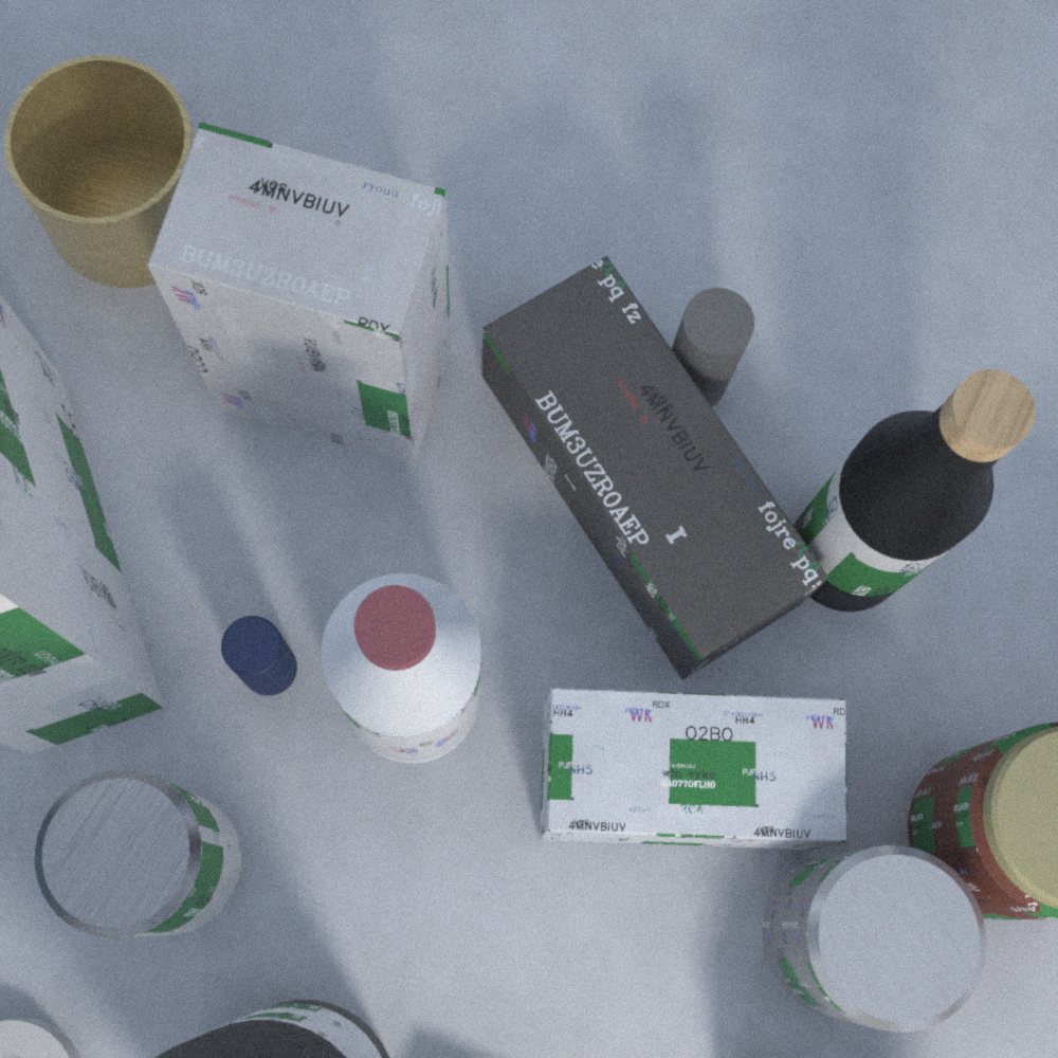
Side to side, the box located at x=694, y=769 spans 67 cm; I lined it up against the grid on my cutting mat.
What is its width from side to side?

Roughly 67 mm. The 67 cm figure must have the wrong number or unit.

